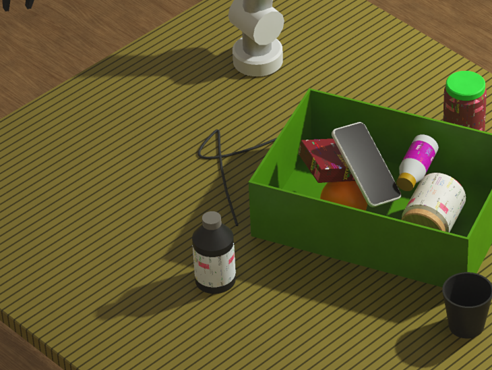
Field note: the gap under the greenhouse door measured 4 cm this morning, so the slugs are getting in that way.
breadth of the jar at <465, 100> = 7 cm.
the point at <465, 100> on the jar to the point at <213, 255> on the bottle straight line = 56 cm.
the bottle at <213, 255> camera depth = 354 cm.
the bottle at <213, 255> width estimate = 6 cm.
